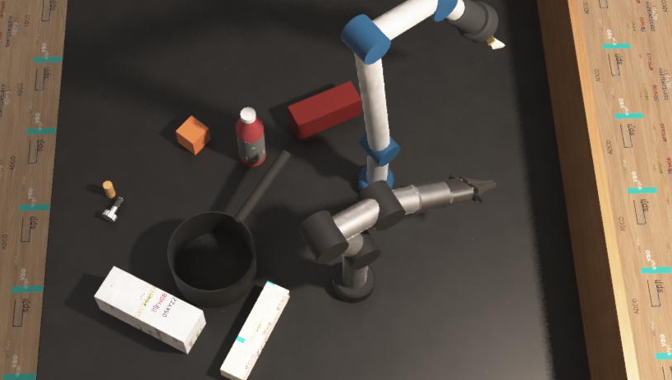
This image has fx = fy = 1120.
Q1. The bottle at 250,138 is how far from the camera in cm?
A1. 225 centimeters

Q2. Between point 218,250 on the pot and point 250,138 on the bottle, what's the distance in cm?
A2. 24 centimeters

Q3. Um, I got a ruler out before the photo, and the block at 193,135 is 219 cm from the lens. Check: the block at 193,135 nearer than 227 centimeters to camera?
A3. Yep

